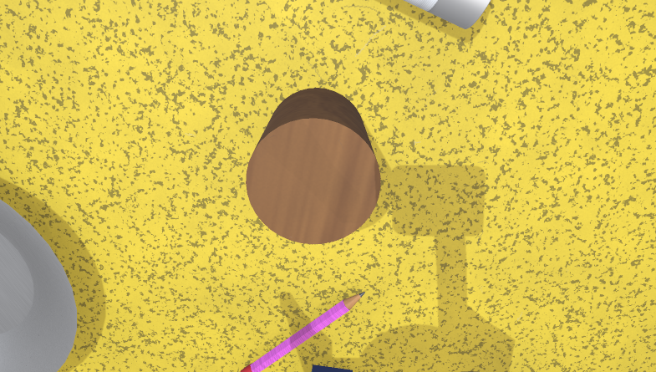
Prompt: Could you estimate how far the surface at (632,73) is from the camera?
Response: about 8 inches

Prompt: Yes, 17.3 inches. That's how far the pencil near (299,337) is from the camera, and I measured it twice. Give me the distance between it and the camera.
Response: 17.3 inches

